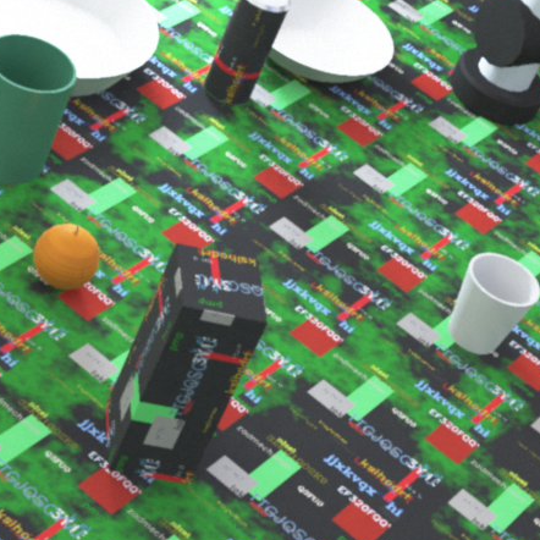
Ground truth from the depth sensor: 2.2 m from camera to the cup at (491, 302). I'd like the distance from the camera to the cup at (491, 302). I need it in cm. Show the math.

Depth ≈ 220.0 cm (your figure)
There's nothing to calculate: the depth is 220.0 cm.
